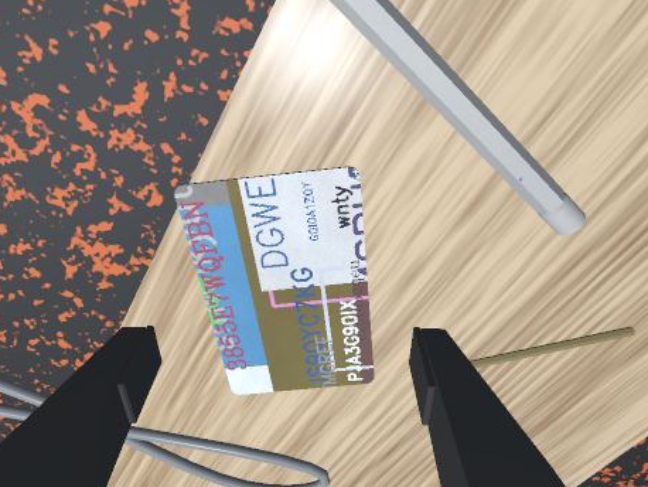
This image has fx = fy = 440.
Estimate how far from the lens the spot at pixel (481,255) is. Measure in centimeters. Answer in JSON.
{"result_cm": 14.1}
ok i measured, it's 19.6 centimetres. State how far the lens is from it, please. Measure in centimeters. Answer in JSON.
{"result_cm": 19.6}
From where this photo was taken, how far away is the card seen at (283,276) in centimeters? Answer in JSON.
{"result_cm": 19.8}
